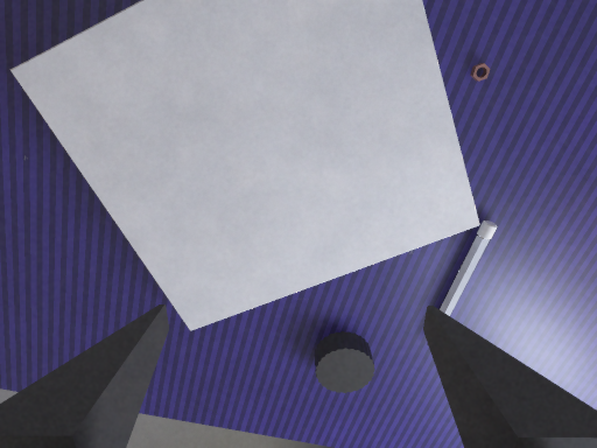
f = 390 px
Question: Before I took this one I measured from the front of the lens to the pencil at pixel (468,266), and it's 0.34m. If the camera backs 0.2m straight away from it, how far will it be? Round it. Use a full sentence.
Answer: It works out to 0.54m.

